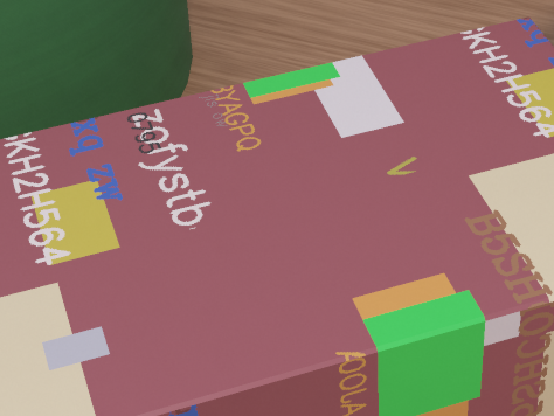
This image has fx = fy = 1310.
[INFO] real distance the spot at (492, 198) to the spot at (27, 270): 102 mm.
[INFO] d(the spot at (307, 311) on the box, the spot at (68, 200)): 65 mm.
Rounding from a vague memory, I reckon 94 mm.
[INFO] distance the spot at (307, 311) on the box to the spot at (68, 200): 65 mm.
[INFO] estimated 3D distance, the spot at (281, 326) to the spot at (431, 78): 89 mm.
